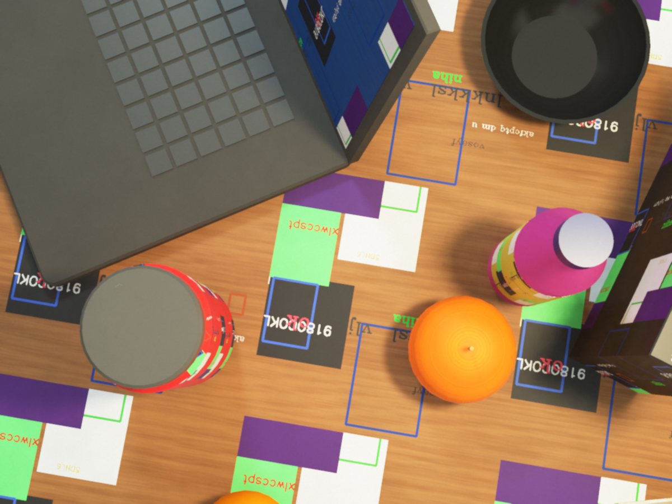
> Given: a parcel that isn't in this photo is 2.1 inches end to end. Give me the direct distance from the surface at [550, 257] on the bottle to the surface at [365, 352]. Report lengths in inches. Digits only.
7
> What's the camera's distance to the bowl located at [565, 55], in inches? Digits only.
25.4
